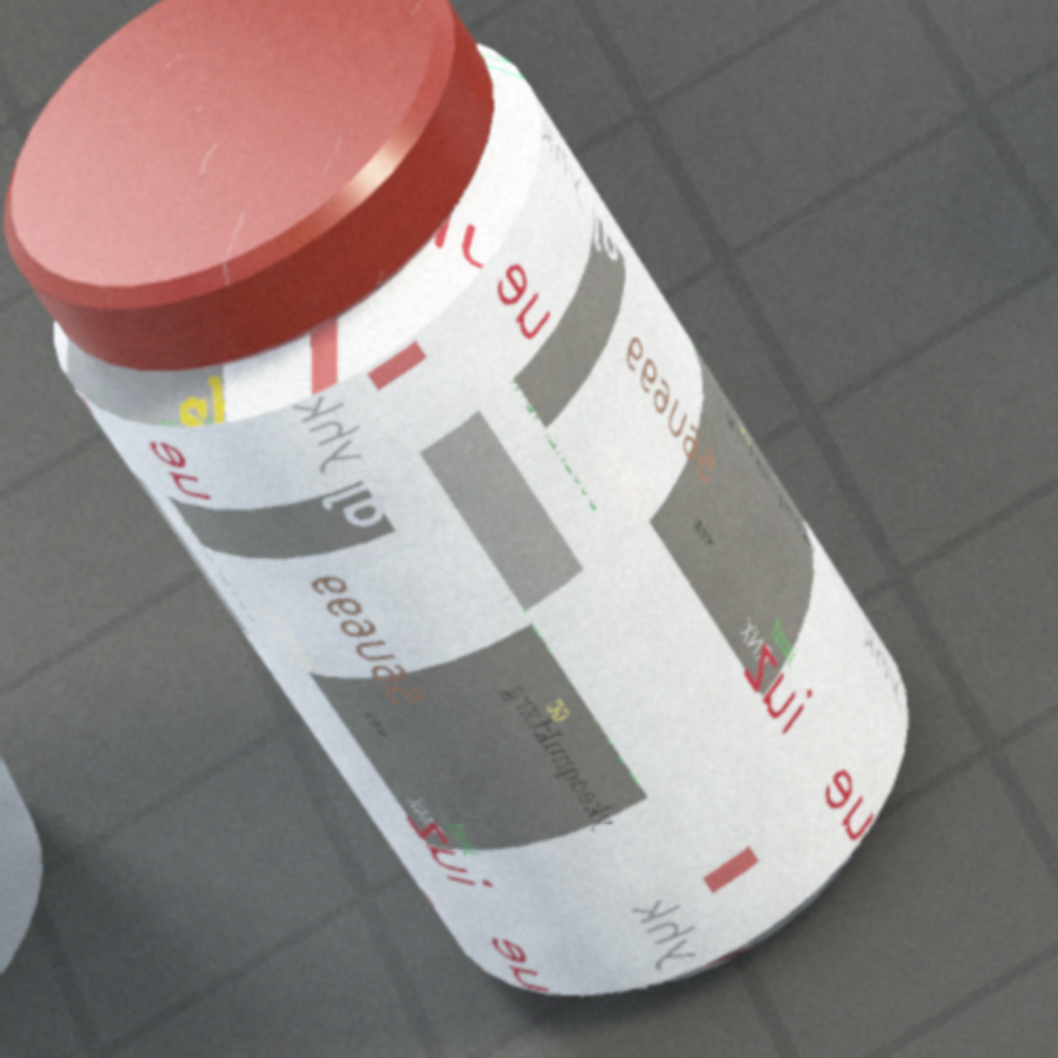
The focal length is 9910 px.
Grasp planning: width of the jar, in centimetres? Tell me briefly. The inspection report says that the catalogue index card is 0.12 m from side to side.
I'd estimate 7 cm.

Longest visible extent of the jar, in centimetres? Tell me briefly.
Looks like 14 cm.

